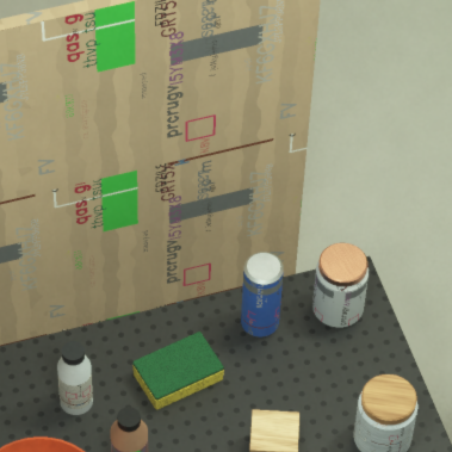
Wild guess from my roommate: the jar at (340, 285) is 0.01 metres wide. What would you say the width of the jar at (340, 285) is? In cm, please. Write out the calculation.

Distance: about 284.2 cm
Opposite edges: (316, 282), (365, 287)
Span in pixels = sqrt((365 - 316)^2 + (287 - 282)^2) = 49 px
Focal length: about 2100 px
Physical span = distance * span in pixels / focal length = 284.2 * 49 / 2100 = 6.6 cm
